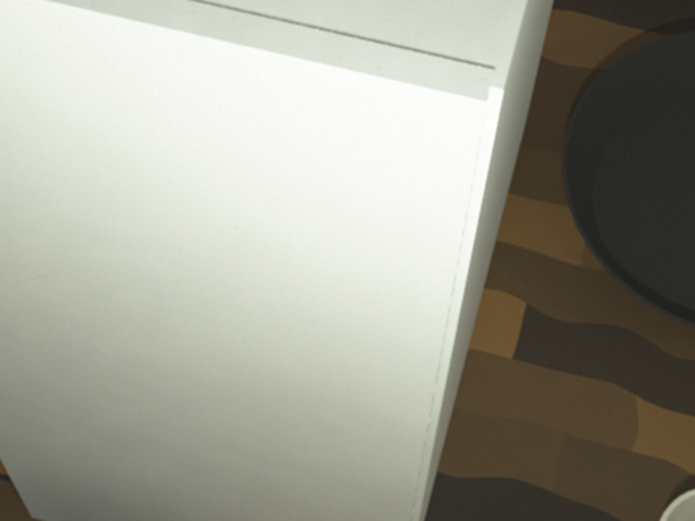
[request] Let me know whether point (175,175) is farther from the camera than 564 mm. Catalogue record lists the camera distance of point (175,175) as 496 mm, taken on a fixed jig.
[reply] No.
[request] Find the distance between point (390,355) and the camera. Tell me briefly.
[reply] 577 mm from the camera.
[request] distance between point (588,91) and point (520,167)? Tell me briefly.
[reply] 71 mm
